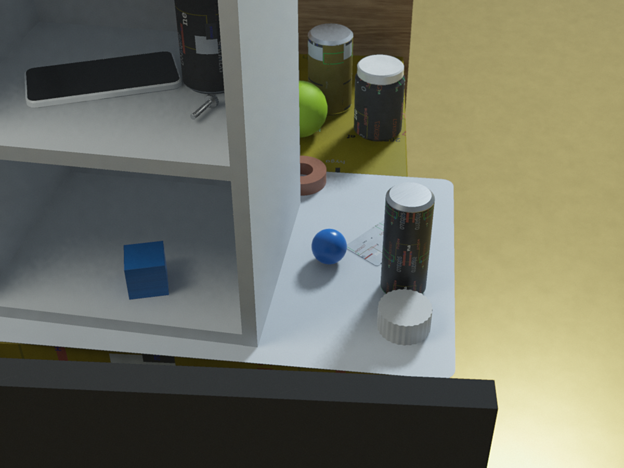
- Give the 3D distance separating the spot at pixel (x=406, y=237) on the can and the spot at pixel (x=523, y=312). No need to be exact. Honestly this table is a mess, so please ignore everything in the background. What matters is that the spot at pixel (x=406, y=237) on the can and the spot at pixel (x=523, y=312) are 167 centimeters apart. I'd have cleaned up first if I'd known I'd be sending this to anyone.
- 167 centimeters.
